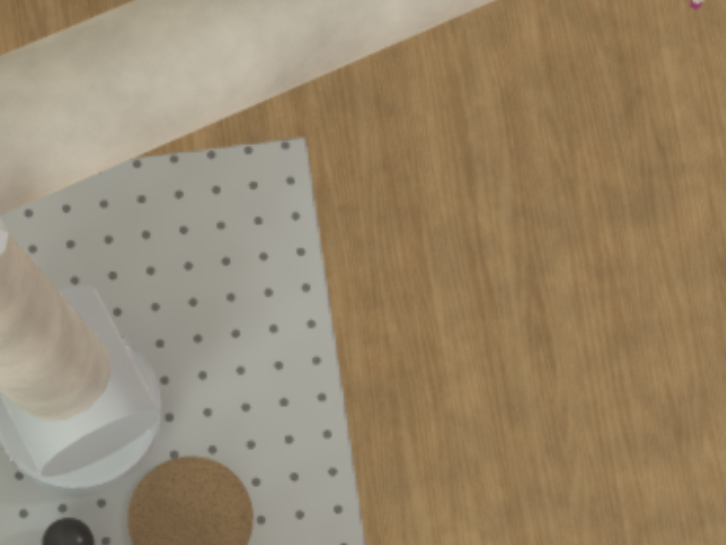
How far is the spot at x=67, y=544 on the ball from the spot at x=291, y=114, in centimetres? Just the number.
106
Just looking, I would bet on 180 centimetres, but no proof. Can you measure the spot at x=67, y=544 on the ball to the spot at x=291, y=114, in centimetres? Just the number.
106
